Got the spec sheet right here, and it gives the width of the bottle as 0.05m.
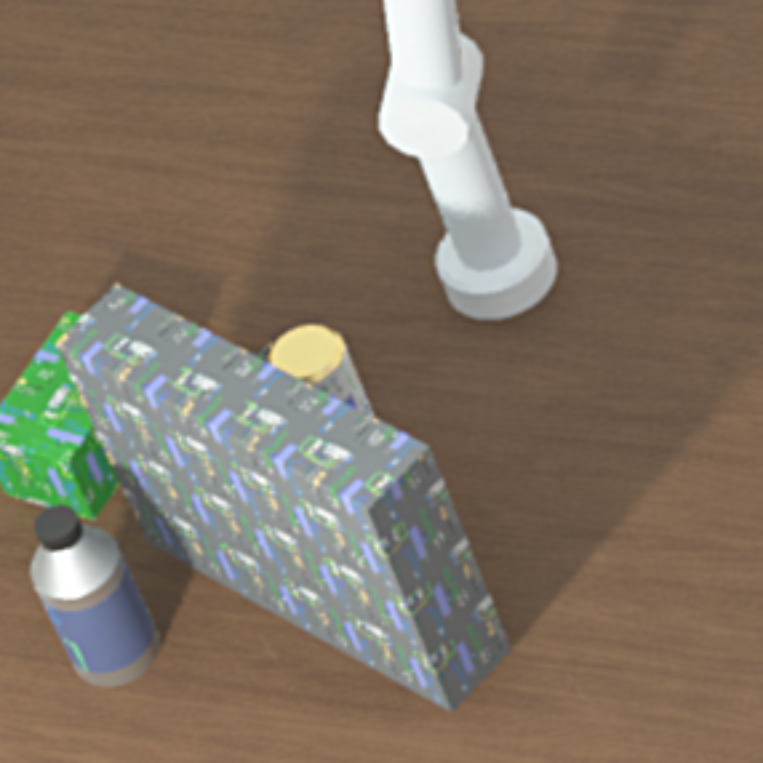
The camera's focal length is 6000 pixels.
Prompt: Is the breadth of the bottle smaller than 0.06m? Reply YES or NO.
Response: YES

